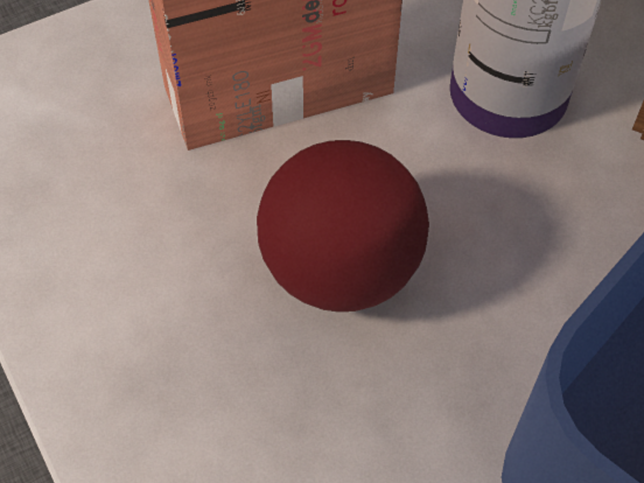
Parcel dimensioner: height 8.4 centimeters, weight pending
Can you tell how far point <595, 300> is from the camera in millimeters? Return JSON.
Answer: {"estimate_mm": 331}
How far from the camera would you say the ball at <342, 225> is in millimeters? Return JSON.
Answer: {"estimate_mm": 377}
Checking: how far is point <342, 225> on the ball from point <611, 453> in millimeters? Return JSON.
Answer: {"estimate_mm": 133}
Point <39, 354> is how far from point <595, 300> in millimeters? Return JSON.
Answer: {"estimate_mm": 217}
